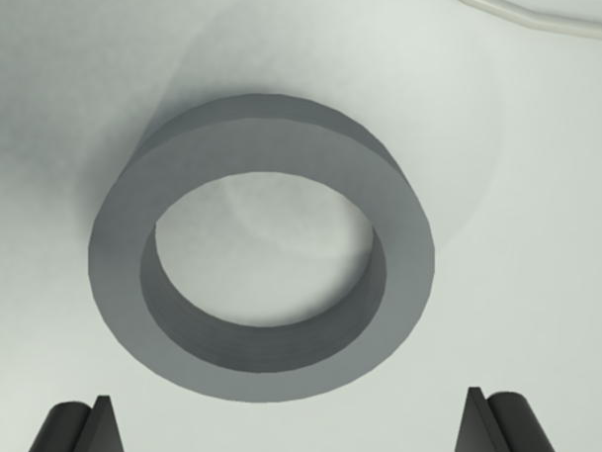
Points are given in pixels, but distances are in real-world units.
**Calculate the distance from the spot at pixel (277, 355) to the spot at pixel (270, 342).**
Around 0.007 m.

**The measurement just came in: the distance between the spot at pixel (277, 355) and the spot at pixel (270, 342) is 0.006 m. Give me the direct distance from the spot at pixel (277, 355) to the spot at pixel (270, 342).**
0.006 m.

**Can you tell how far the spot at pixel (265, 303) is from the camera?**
Around 0.154 m.

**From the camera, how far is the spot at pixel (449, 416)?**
Around 0.185 m.

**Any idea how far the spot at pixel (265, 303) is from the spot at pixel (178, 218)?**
Around 0.038 m.

